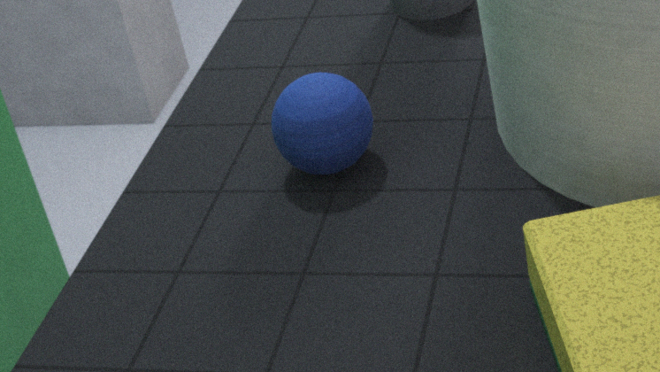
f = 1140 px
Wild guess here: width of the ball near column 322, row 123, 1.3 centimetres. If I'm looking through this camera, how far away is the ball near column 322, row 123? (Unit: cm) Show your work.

Physical size ~ 4.1 cm
Opposite edges: (272, 123), (372, 123)
Size in pixels = 372 - 272 = 100 px
Distance from the camera = focal length * physical size / size in pixels = 1140 * 4.1 / 100 = 46.7 cm
